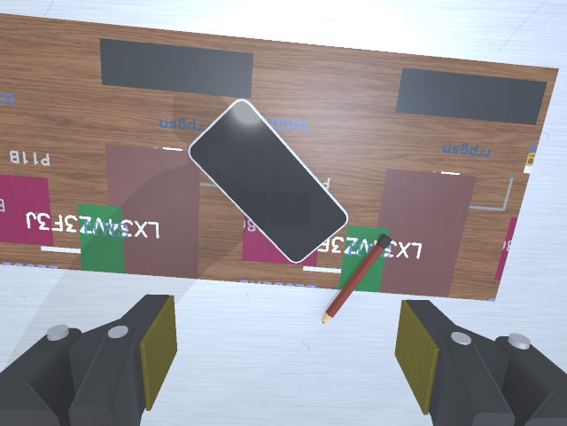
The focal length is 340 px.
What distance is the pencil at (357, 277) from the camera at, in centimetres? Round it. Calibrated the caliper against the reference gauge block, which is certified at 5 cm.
33
